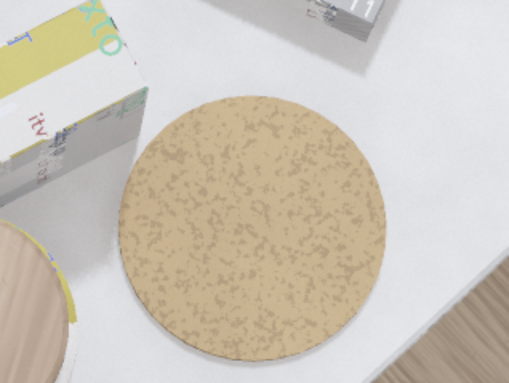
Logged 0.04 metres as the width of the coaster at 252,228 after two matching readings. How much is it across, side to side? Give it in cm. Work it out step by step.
True size = 4.0 cm, as given
No estimate is needed, so the answer is 4.0 cm.
